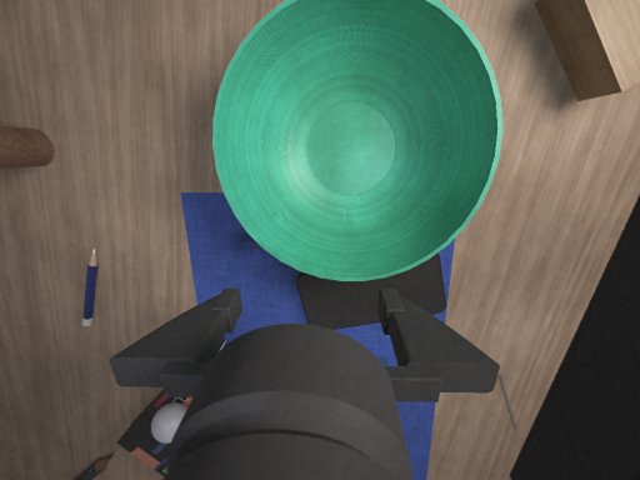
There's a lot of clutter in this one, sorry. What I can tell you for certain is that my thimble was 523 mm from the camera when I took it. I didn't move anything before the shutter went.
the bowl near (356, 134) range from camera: 267 mm
